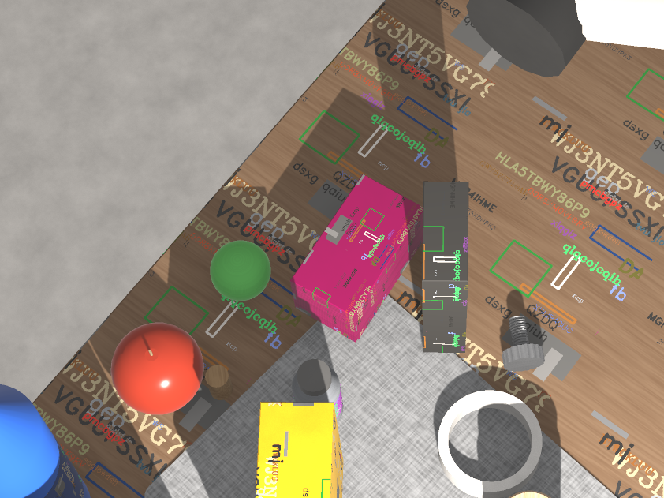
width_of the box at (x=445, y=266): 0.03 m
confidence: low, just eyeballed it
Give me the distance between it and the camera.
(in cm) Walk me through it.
True span ≈ 3.9 cm
Endpoints: (422, 266), (467, 267)
Span in the image = √((467 − 422)² + (267 − 266)²) = 45 px
Focal length ≈ 1840 px
Distance from the camera = focal length × true span / span in the image = 1840 × 3.9 / 45 = 159.5 cm
